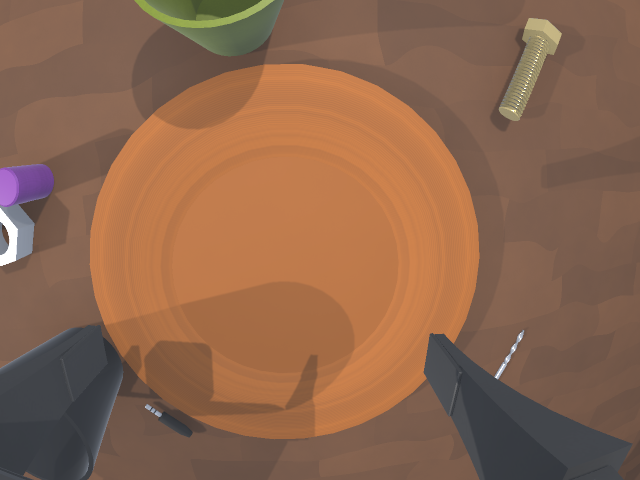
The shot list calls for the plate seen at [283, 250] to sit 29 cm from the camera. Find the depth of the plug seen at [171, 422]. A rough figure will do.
about 24 cm
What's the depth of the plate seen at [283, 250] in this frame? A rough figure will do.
about 23 cm
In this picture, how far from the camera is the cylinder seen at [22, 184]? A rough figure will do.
about 17 cm
